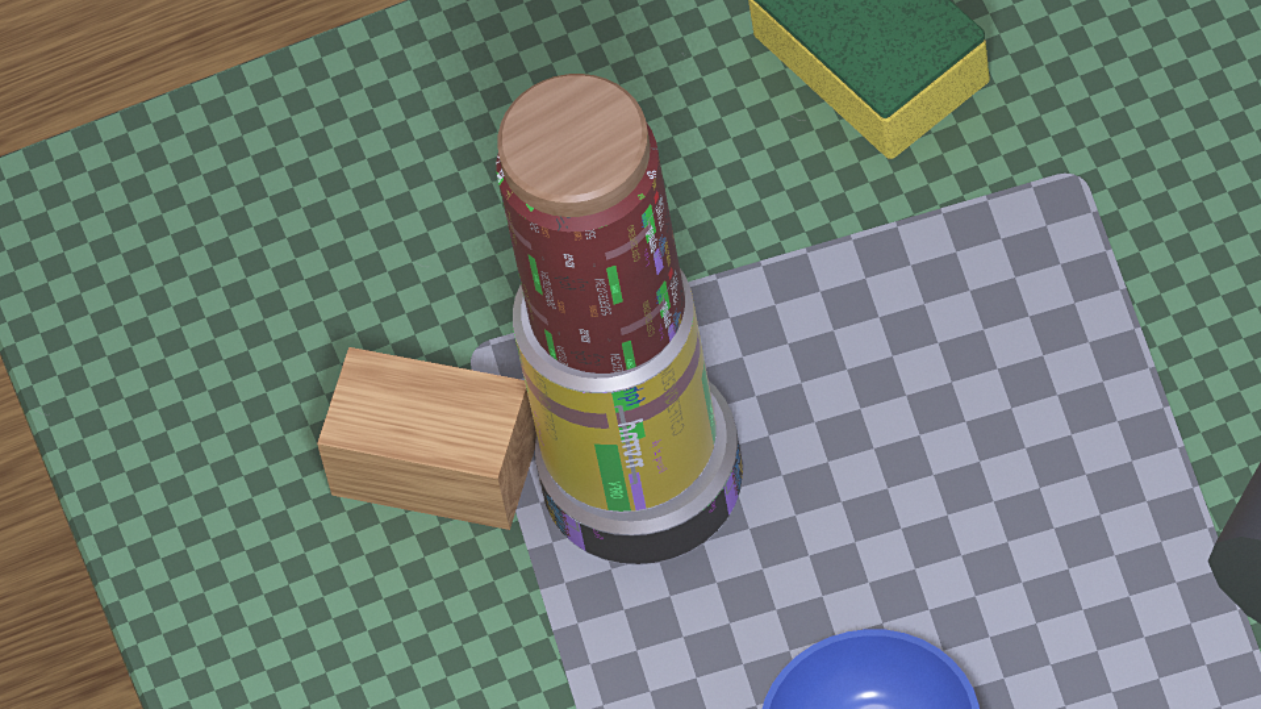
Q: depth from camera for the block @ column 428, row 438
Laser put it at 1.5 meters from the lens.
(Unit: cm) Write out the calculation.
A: Distance ≈ 150.0 cm (given)
Answer: 150.0 cm
